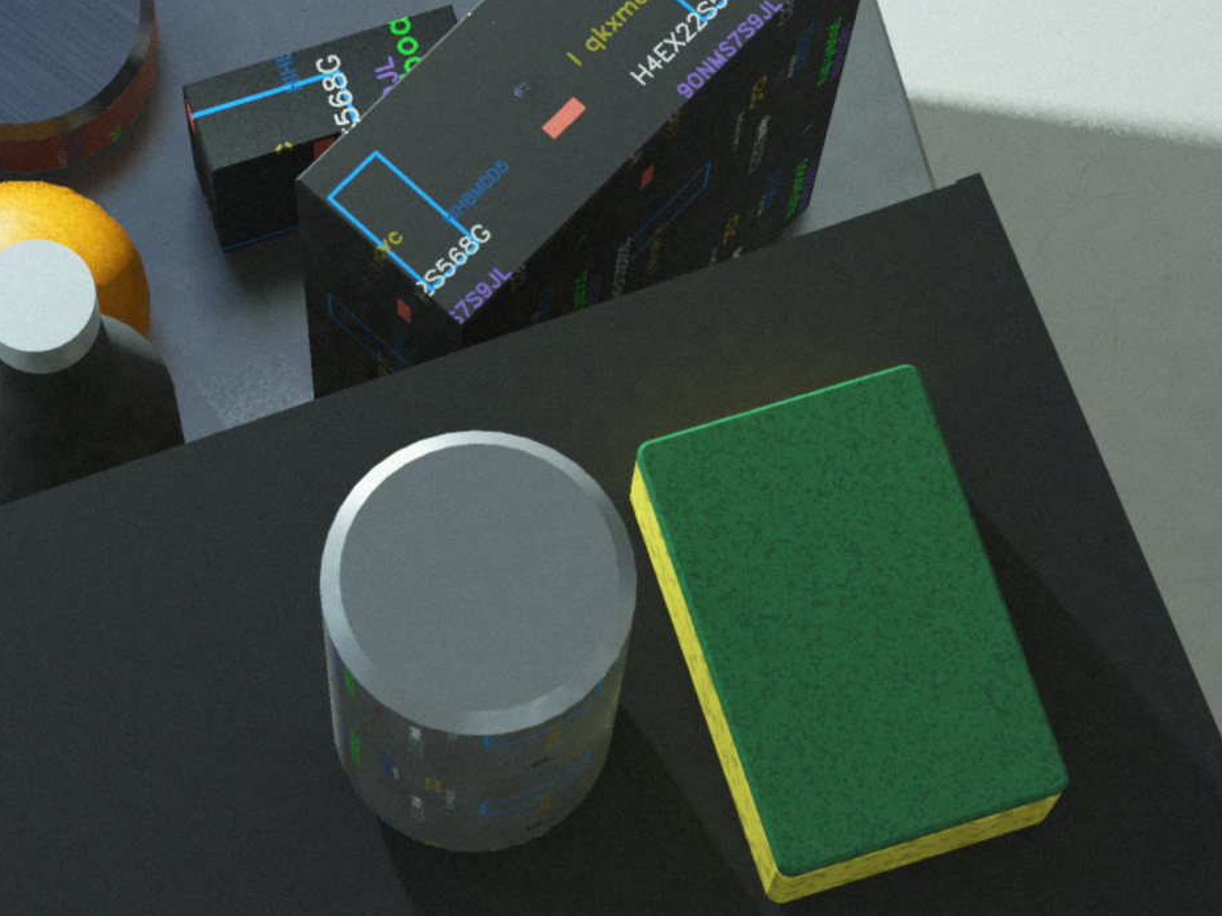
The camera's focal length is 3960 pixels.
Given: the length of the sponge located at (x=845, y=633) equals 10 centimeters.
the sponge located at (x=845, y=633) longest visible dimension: 10 centimeters.
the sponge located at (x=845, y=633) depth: 81.8 centimeters.
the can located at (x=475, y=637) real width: 5.6 centimeters.
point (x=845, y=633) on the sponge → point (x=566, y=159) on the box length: 16.2 centimeters.
